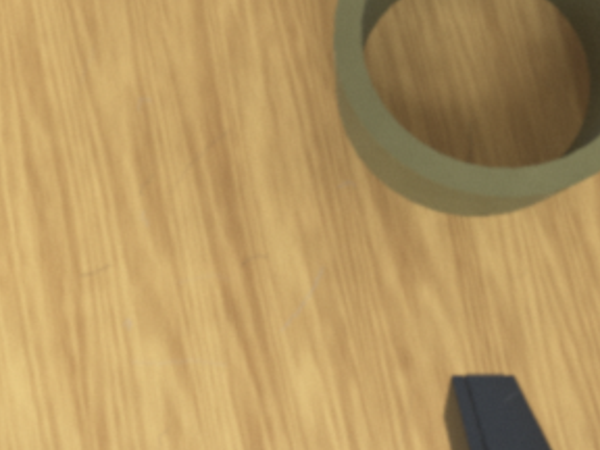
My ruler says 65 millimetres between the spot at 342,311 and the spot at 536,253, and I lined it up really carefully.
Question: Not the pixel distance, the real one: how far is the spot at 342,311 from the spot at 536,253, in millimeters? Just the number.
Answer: 65

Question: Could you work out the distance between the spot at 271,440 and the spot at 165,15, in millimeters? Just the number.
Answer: 149

